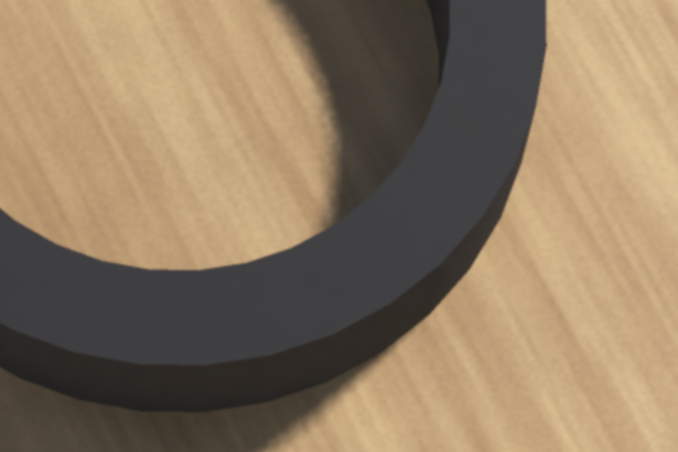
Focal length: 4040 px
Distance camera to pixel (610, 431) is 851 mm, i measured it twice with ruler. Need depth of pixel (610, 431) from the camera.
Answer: The depth is 851 mm.
